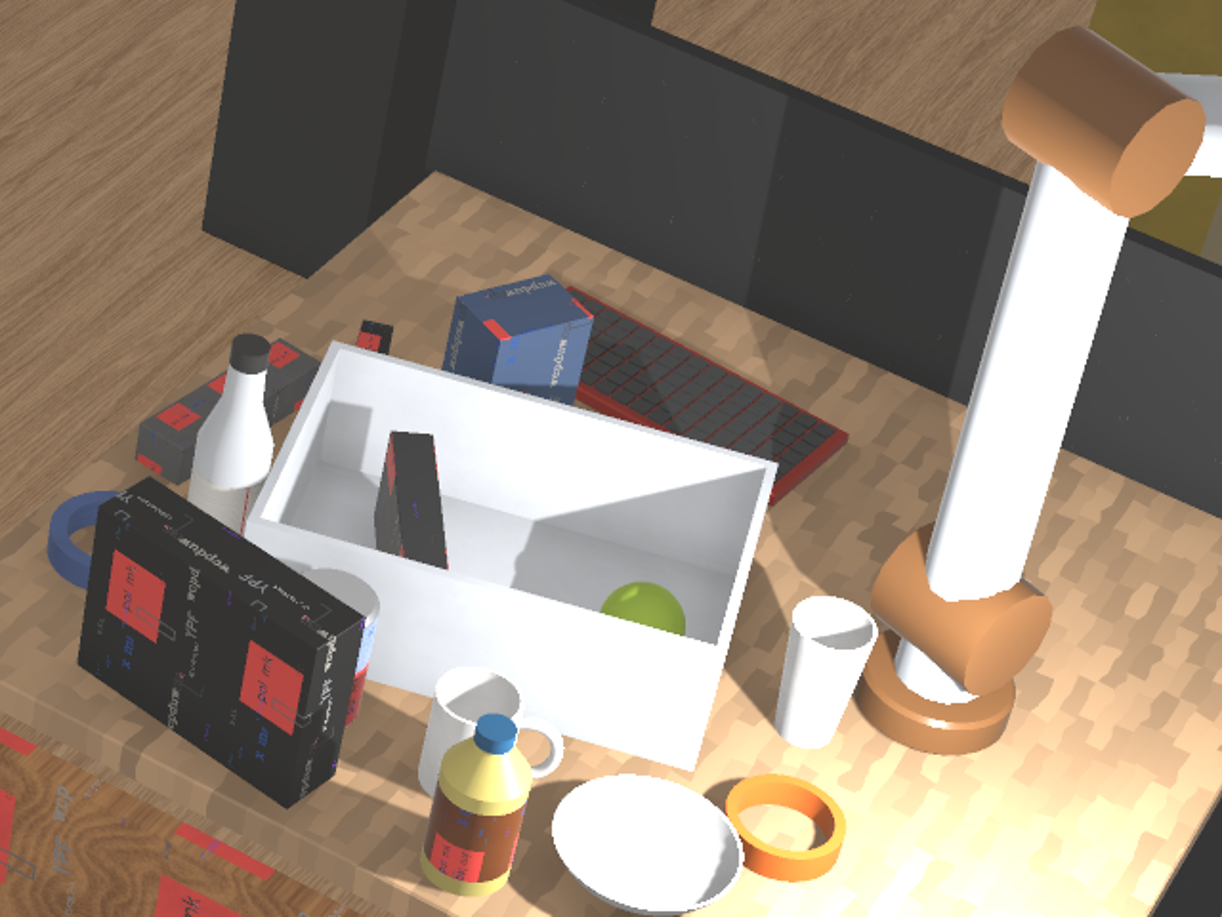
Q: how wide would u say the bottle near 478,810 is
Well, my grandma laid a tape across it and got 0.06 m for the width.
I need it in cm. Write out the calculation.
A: Actual size ~ 6.0 cm, as given
Answer: 6.0 cm
